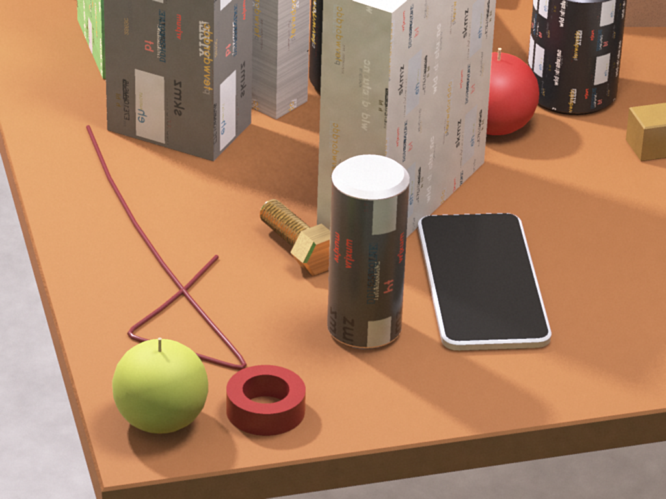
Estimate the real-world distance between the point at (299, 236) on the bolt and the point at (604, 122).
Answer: around 0.3 m
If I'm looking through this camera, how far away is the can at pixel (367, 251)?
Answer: around 1.8 m
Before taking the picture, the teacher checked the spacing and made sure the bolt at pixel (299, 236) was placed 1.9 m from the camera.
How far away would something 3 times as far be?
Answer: 5.7 m
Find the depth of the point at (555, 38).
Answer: around 2.1 m
